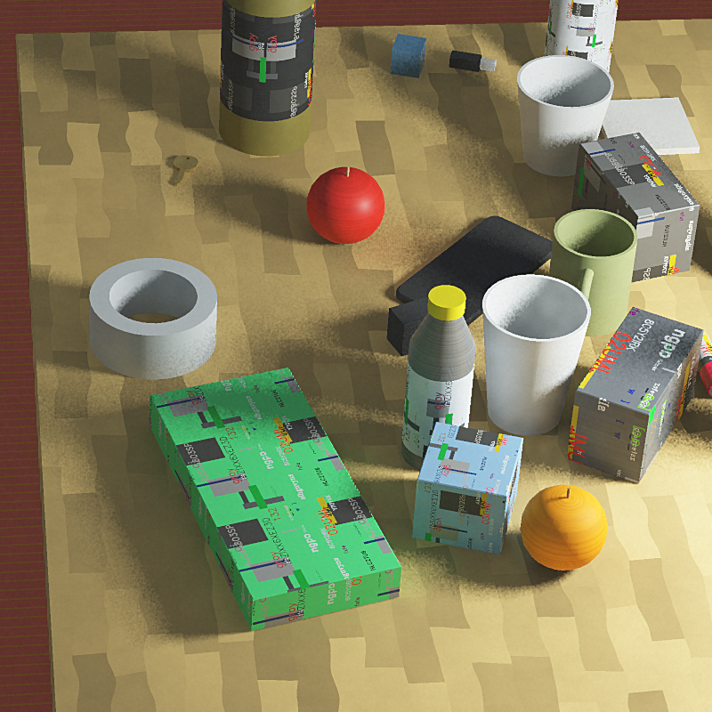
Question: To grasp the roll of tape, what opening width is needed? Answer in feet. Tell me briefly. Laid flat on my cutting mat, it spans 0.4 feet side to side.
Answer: 0.4 feet

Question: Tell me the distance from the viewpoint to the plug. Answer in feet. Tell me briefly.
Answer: It's 10.5 feet away.

